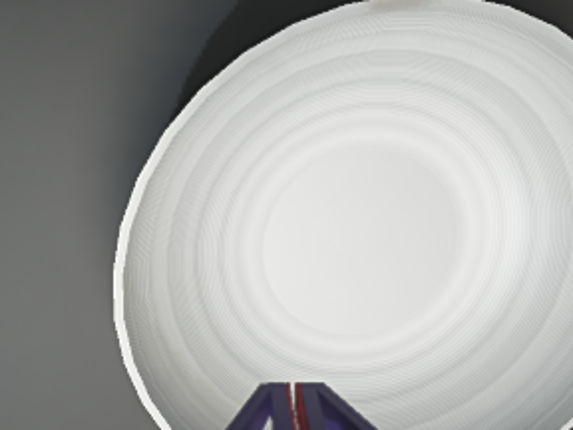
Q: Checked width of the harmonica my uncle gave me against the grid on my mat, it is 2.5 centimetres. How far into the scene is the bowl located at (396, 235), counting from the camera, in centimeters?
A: 29.6
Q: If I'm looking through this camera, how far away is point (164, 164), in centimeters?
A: 23.6
